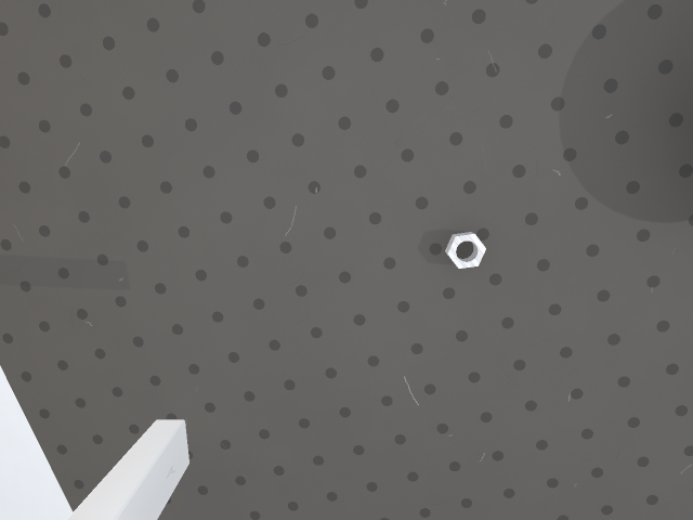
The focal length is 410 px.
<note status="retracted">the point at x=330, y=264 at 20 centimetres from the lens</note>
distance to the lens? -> 17.2 centimetres
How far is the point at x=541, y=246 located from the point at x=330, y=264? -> 8.5 centimetres
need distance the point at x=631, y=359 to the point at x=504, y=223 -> 7.8 centimetres
